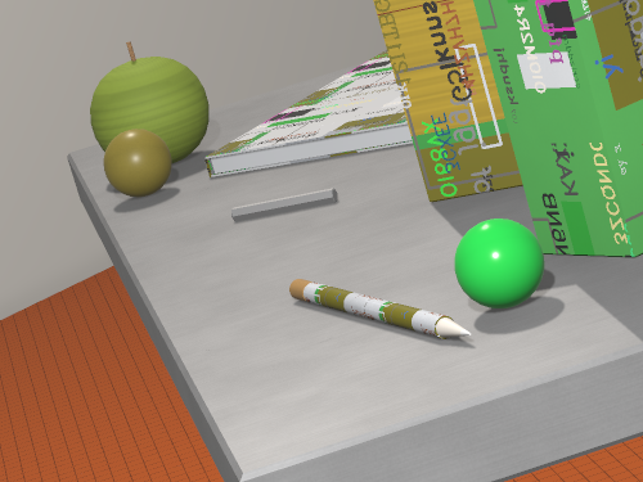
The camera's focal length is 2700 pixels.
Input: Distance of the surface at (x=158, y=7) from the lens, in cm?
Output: 487.9
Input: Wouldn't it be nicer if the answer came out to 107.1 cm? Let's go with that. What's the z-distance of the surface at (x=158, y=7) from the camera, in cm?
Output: 487.9
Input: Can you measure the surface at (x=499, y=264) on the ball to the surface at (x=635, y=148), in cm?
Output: 7.4
